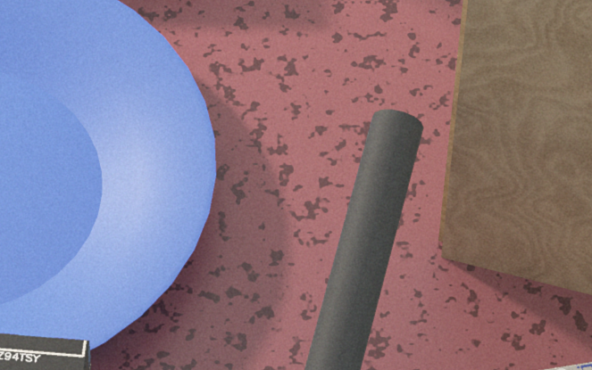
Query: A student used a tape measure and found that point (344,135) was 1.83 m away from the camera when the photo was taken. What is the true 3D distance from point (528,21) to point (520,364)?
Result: approximately 0.22 m
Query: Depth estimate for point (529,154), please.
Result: approximately 1.69 m
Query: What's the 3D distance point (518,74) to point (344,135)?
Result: approximately 0.21 m
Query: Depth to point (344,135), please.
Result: 1.83 m
